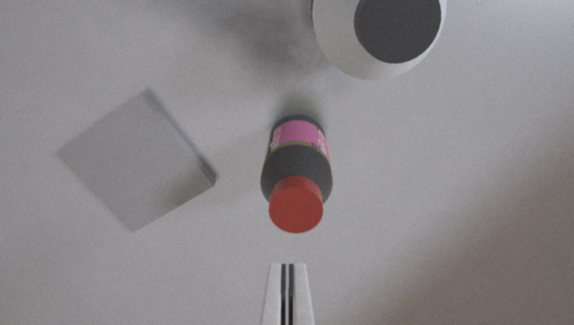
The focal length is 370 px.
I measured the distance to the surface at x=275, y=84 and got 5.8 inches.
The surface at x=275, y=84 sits 5.8 inches from the camera.
